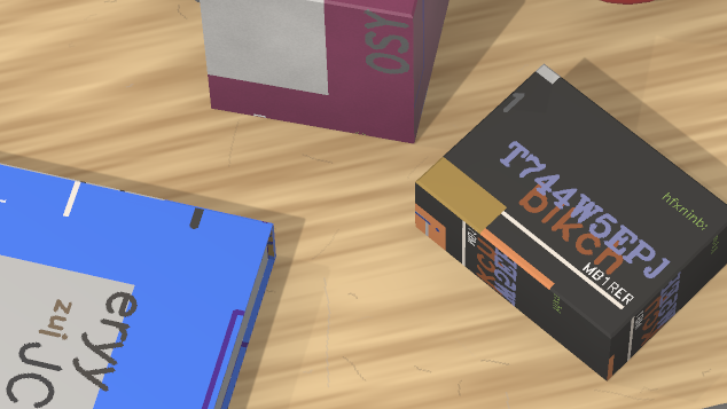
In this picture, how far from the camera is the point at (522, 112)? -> ~108.3 centimetres
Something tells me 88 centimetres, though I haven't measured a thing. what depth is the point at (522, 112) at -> ~108.3 centimetres
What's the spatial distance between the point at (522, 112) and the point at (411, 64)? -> ~4.1 centimetres
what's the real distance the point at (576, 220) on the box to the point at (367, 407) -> ~8.8 centimetres
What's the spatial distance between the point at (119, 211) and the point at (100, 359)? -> ~5.3 centimetres
